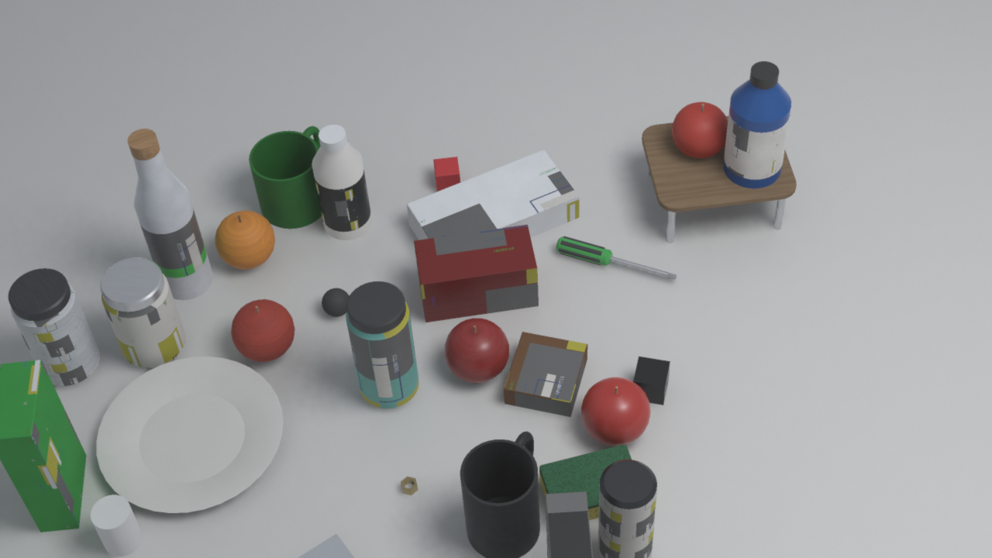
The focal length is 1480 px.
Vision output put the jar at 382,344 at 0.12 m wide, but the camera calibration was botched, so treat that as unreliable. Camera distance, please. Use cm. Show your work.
Real span ≈ 6.3 cm
Edge pixels: (352, 350), (412, 338)
Apparent span = √((412 − 352)² + (350 − 338)²) = 61 px
Distance = focal length × real span ÷ apparent span = 1480 × 6.3 ÷ 61 = 152.9 cm
